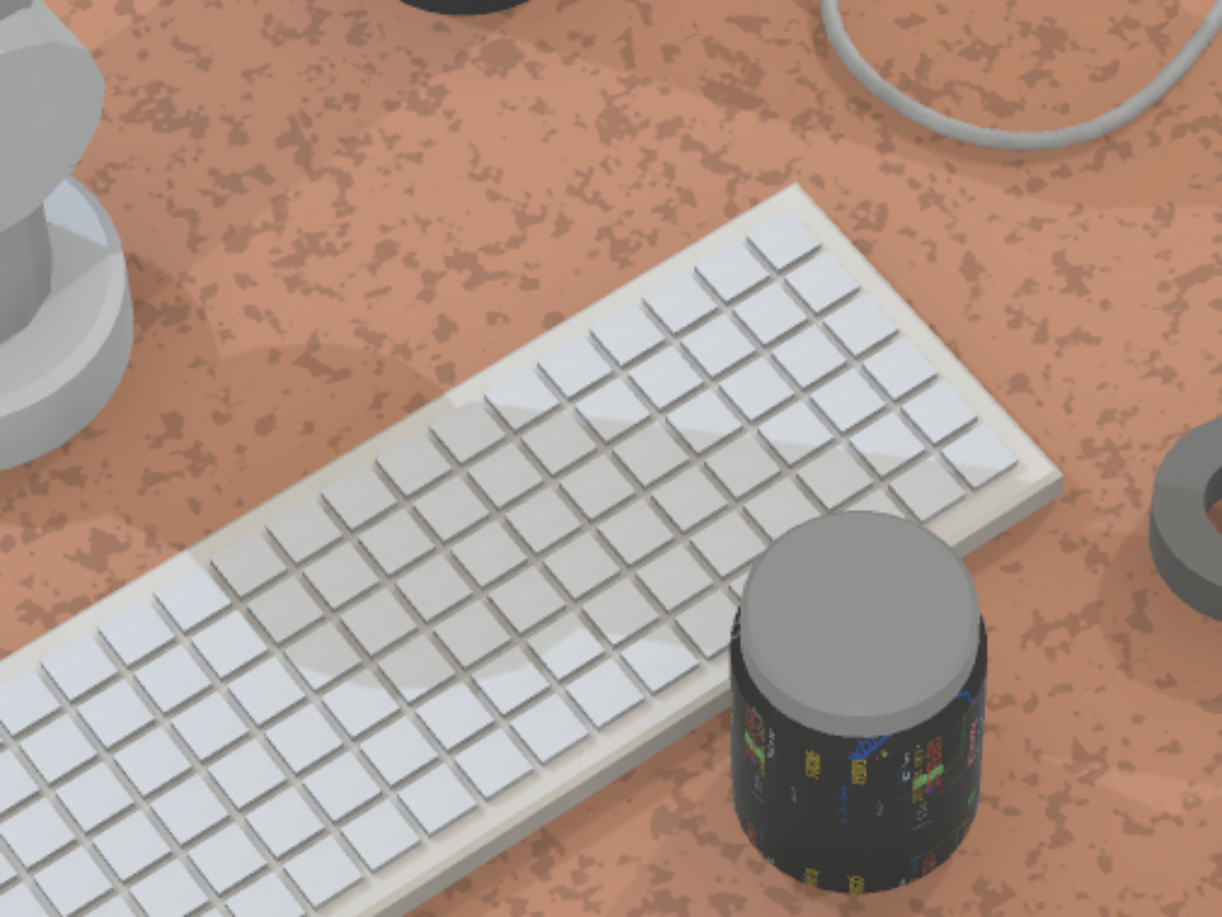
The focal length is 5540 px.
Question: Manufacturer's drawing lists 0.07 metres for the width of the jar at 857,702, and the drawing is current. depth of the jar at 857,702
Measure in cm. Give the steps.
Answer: Actual size: about 7.0 cm (your figure)
Endpoints: (731, 701), (983, 701)
Size in the image = 983 - 731 = 252 px
Depth = focal length * actual size / size in the image = 5540 * 7.0 / 252 = 153.9 cm
